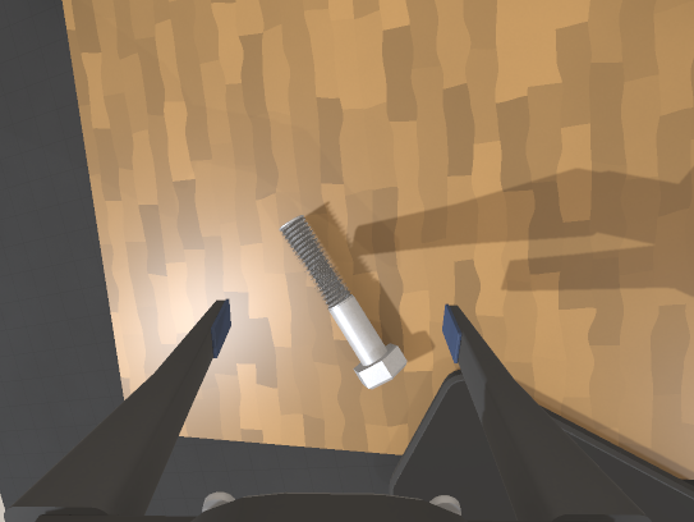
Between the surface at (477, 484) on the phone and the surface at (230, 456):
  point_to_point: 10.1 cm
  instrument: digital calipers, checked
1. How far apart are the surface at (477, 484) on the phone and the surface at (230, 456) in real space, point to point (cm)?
10.1 cm
